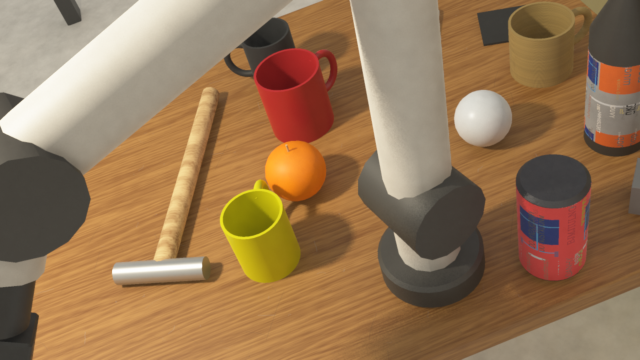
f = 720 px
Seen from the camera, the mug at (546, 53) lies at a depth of 875 millimetres.
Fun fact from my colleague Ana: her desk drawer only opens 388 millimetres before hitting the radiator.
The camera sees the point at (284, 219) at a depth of 767 millimetres.
